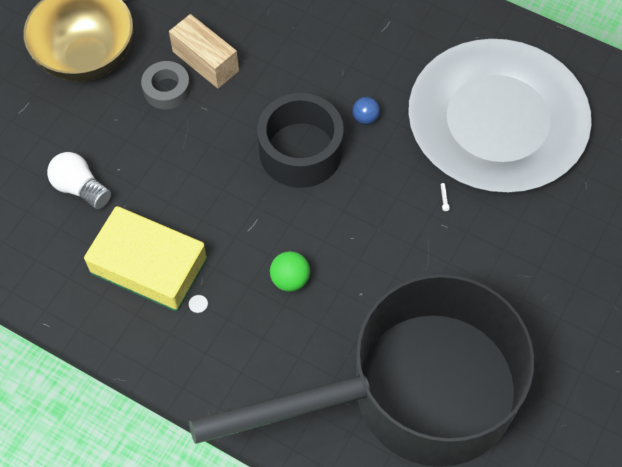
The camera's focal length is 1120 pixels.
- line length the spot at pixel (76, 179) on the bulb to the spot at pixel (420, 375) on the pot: 43 cm
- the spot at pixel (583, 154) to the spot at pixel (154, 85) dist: 50.9 cm
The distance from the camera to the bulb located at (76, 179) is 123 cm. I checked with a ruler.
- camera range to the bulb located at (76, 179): 123 cm
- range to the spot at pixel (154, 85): 132.8 cm
